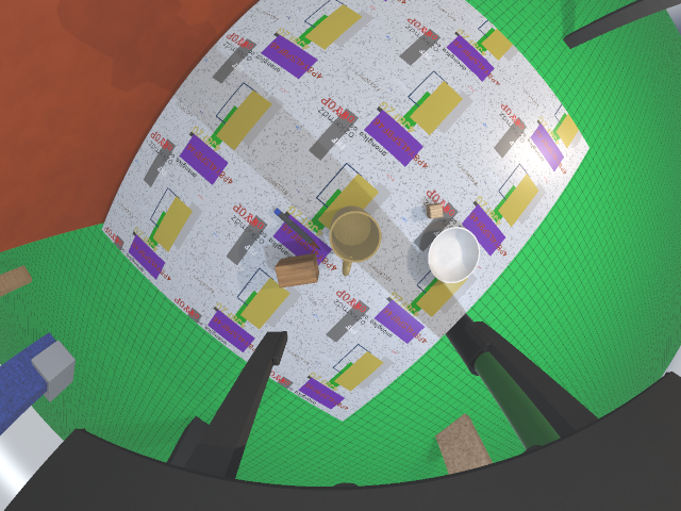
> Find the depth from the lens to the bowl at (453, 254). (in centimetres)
52.5
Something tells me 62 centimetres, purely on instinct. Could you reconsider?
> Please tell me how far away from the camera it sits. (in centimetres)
52.5
